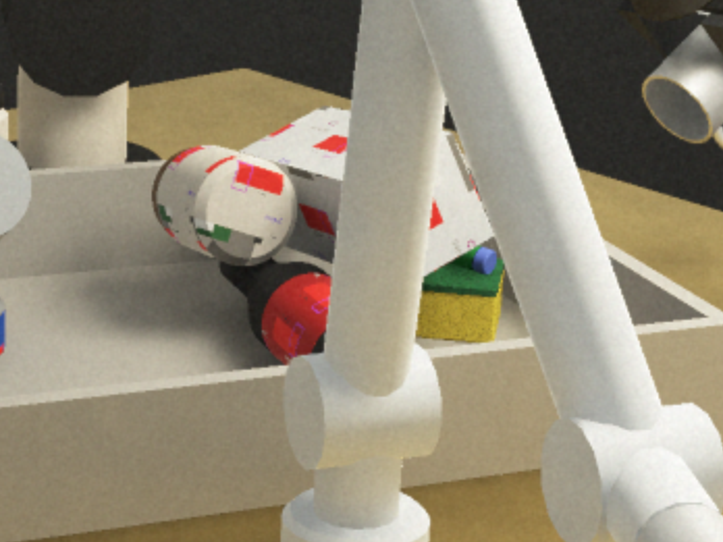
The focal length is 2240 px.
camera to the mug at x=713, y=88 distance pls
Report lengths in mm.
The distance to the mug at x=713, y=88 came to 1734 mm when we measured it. 1734
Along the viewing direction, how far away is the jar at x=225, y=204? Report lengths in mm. 1391
